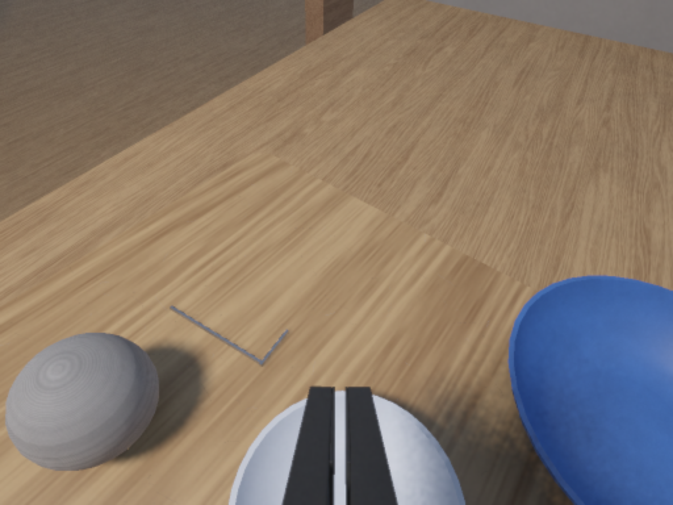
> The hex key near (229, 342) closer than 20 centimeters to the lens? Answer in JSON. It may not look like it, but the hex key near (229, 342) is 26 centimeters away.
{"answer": false}
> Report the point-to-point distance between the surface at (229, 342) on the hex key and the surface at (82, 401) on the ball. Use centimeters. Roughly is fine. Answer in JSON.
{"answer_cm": 10}
